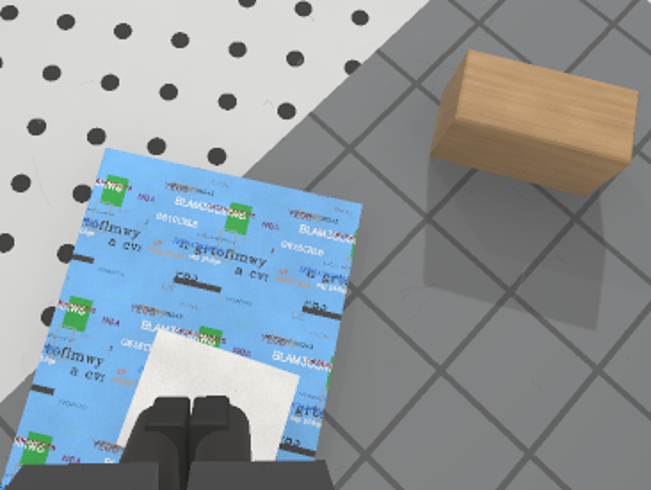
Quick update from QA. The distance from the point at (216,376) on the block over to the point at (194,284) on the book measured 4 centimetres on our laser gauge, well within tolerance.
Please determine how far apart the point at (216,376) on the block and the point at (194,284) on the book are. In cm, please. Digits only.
4
